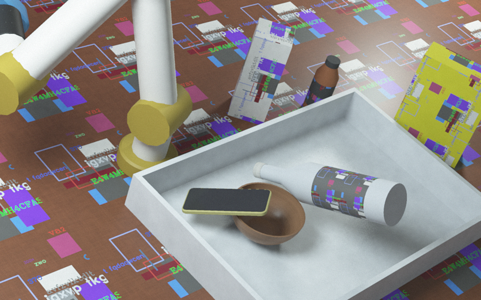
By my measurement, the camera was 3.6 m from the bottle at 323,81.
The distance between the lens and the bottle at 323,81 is 3.6 m.
